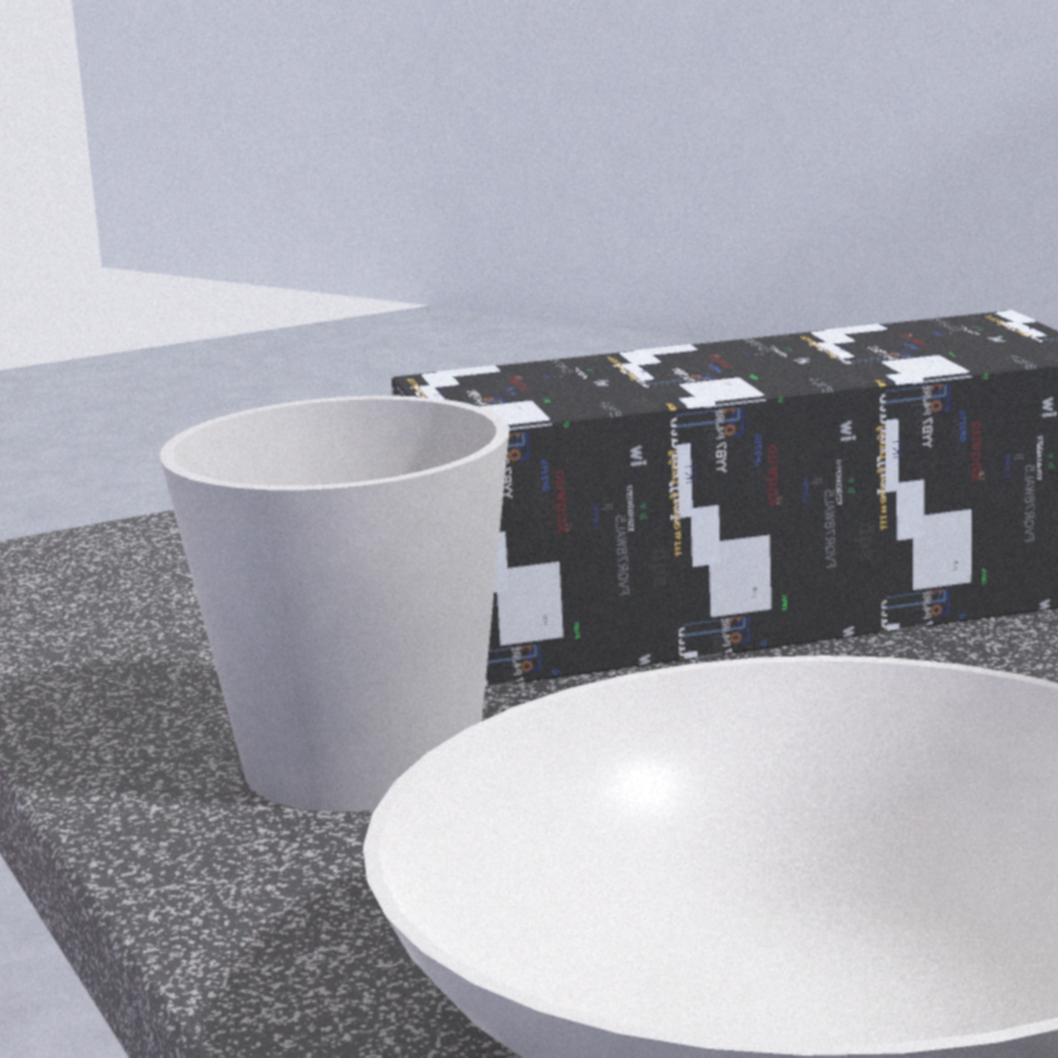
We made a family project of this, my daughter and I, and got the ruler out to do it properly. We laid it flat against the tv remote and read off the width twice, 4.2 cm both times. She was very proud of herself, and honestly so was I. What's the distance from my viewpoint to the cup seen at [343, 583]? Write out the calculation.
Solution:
Actual size: about 7.0 cm
Opposite edges: (199, 604), (491, 604)
Apparent size = 491 - 199 = 292 px
Focal length: about 2260 px
Distance = focal length * actual size / apparent size = 2260 * 7.0 / 292 = 54.2 cm
